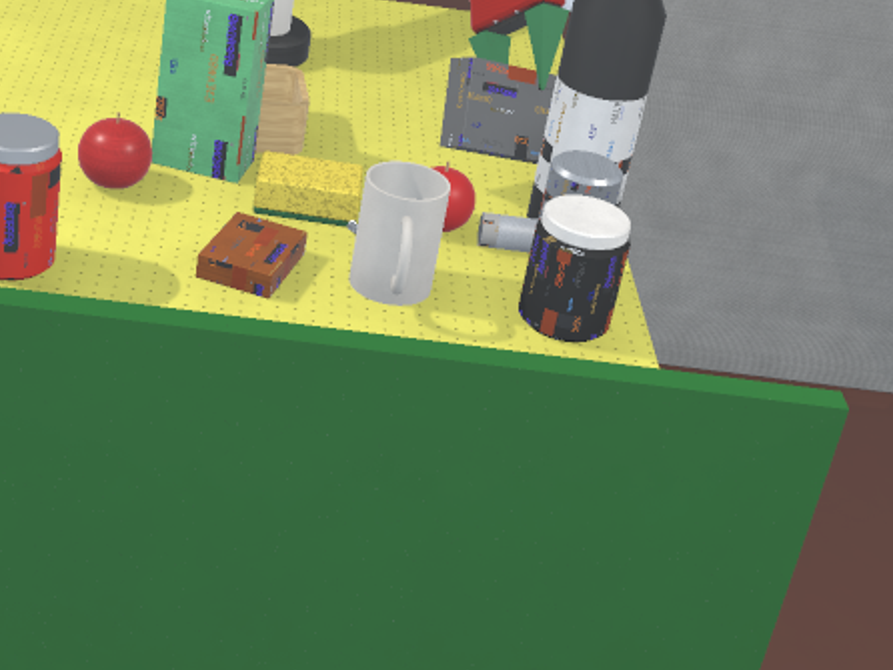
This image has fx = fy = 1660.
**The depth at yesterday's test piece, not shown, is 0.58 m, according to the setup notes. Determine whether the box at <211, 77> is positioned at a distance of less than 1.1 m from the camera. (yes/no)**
No.

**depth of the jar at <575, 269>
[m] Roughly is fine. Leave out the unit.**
1.4

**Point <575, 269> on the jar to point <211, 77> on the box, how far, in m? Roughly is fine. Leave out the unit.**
0.4

